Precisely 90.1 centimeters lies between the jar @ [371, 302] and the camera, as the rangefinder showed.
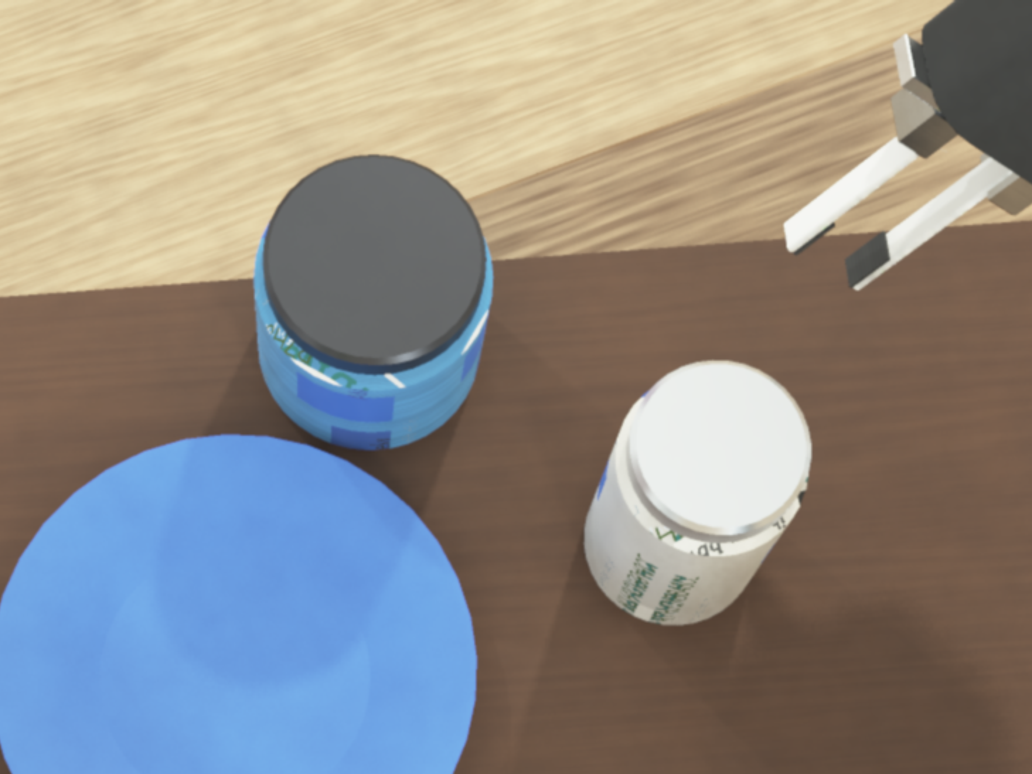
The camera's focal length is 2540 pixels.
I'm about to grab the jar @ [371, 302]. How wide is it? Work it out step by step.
Distance from the camera ≈ 90.1 cm (as stated)
Edges: (255, 302), (490, 302)
Size in pixels = 490 - 255 = 235 px
Physical size = distance from the camera × size in pixels / focal length = 90.1 × 235 / 2540 = 8.3 cm
